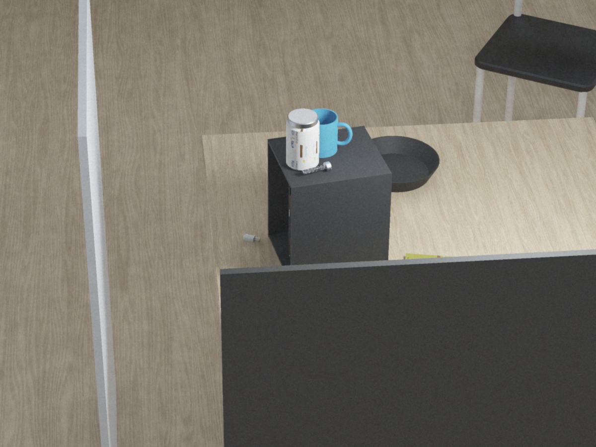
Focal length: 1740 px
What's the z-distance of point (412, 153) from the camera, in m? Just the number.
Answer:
4.79
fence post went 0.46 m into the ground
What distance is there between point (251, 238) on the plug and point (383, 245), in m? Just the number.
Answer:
0.36
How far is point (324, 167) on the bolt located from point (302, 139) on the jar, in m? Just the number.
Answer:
0.09
